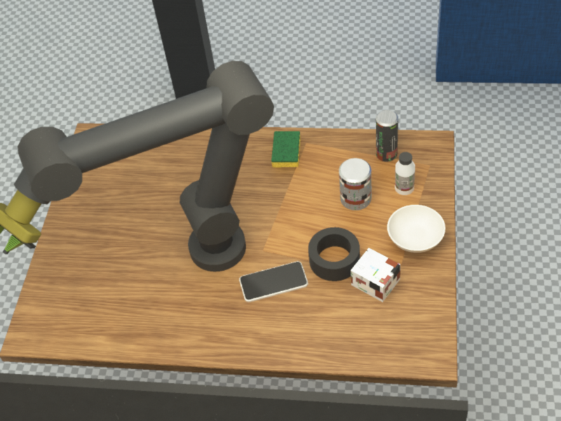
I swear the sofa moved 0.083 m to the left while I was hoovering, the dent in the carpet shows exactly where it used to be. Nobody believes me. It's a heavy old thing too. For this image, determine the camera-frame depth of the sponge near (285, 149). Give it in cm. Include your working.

Physical span ≈ 6.6 cm
Opposite edges: (272, 149), (299, 149)
Span in pixels = 299 - 272 = 27 px
Focal length ≈ 900 px
Distance from the camera = focal length × physical span / span in pixels = 900 × 6.6 / 27 = 220.0 cm
